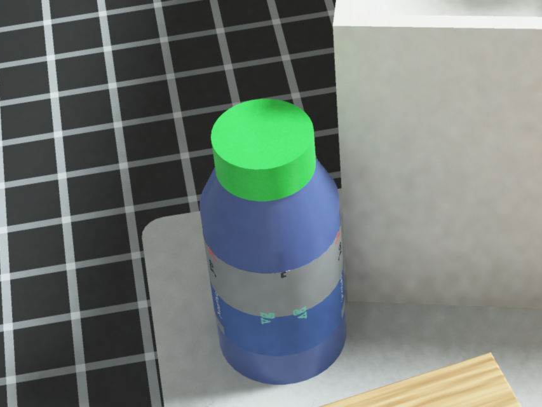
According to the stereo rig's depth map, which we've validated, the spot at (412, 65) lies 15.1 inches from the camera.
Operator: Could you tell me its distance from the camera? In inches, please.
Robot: 15.1 inches
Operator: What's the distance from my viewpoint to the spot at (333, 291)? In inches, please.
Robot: 16.4 inches
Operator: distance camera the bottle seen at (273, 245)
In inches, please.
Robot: 15.4 inches
